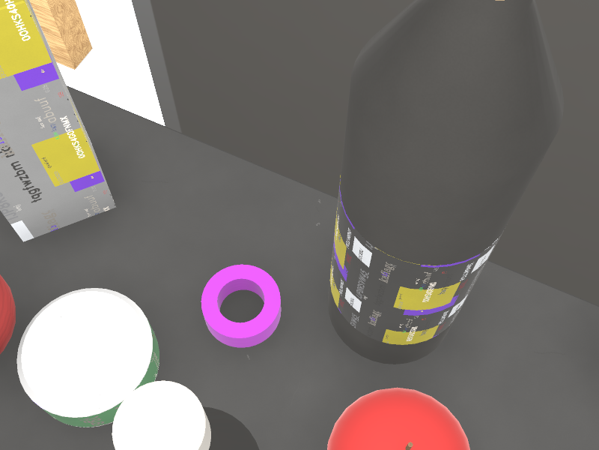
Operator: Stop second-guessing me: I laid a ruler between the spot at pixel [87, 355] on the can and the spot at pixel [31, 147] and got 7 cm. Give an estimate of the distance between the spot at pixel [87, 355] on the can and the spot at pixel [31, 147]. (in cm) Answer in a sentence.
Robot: Between the spot at pixel [87, 355] on the can and the spot at pixel [31, 147], the distance is 7 cm.
